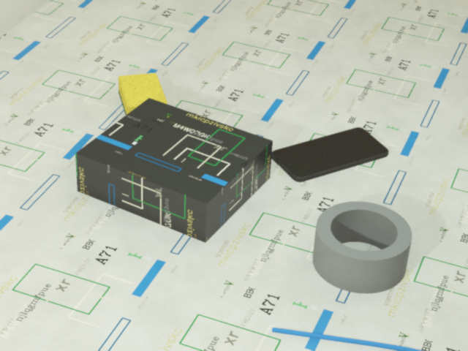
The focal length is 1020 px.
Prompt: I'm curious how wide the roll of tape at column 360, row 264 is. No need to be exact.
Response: 0.11 m

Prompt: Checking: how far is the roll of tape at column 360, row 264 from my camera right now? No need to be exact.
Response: 1.11 m

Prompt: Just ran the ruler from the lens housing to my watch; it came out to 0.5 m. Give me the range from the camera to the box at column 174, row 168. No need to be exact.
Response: 1.22 m

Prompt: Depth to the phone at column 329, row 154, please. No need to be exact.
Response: 1.35 m

